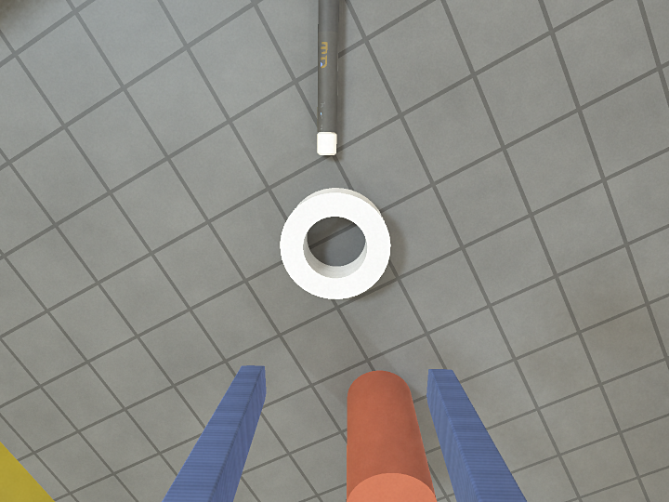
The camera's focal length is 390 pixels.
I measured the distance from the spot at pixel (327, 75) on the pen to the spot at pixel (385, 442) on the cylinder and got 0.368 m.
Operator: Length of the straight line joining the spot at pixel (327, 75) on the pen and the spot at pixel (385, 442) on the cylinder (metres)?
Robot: 0.368 m.
